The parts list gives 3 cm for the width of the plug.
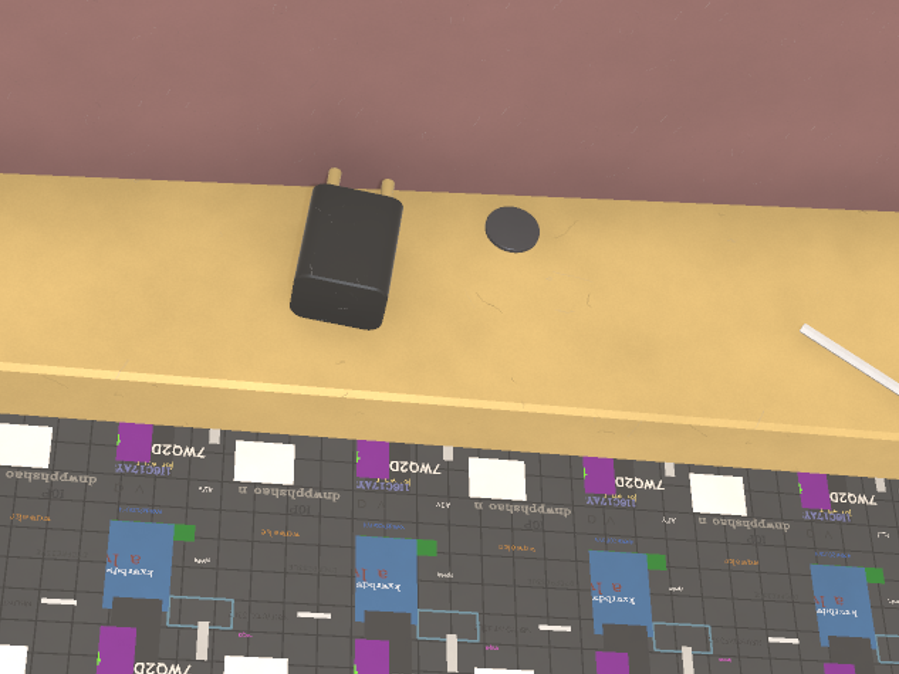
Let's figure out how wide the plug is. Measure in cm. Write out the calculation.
Physical span ≈ 3.0 cm (given)
So the width is 3.0 cm.
